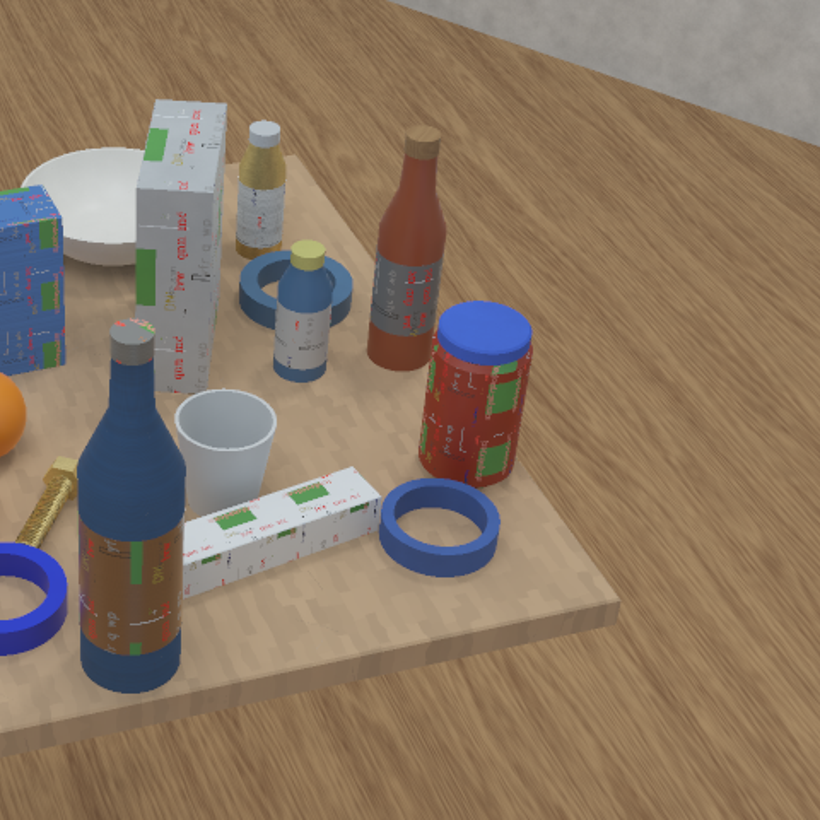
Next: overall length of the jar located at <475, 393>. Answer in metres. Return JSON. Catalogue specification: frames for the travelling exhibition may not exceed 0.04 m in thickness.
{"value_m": 0.15}
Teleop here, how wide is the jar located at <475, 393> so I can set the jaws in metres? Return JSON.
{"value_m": 0.08}
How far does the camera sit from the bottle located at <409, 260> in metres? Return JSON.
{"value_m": 1.62}
